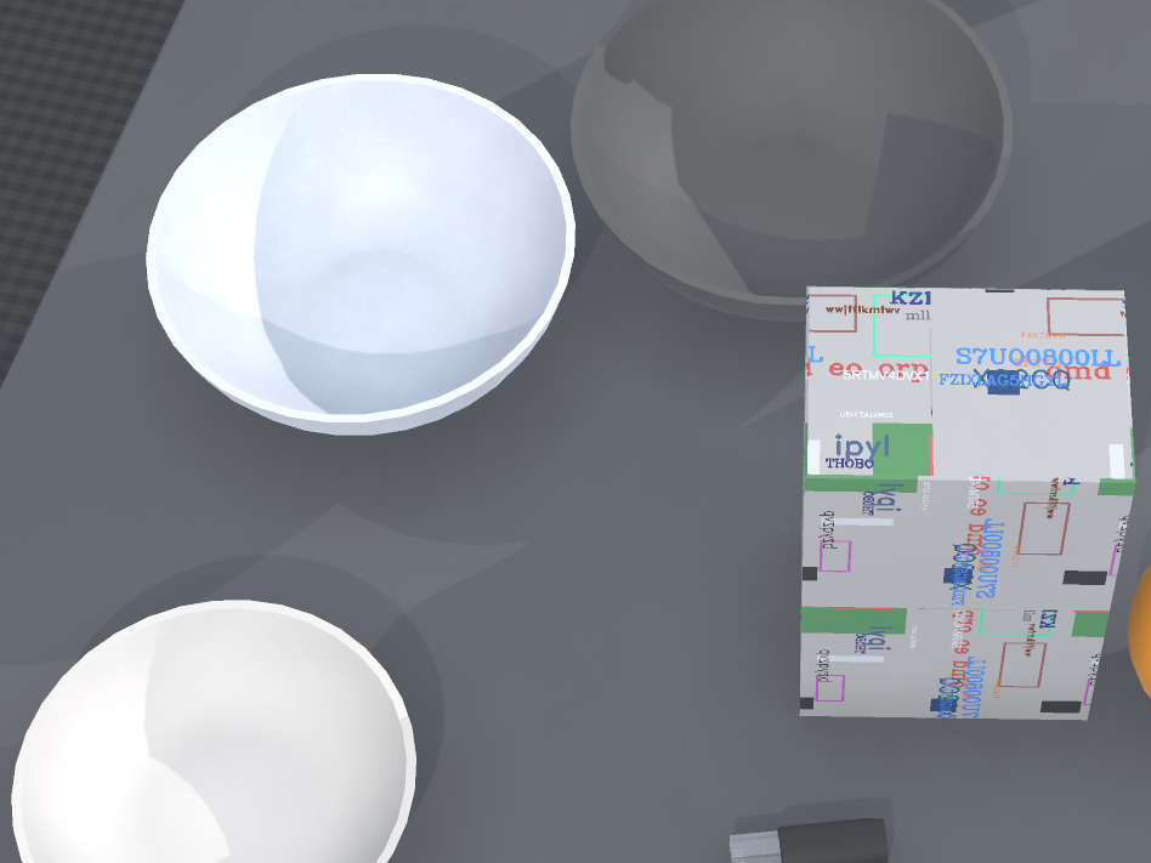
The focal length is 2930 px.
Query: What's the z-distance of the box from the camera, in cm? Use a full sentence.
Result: Seen from the camera, the box lies at a depth of 81.7 centimeters.
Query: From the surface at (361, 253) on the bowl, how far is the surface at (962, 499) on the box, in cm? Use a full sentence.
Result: From the surface at (361, 253) on the bowl to the surface at (962, 499) on the box it is 29.8 centimeters.
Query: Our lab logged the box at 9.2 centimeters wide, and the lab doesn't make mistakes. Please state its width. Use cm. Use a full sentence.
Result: The width across the box works out to 9.2 centimeters.
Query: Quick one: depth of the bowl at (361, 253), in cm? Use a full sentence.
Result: Measured from the camera, the bowl at (361, 253) is 103.2 centimeters away.
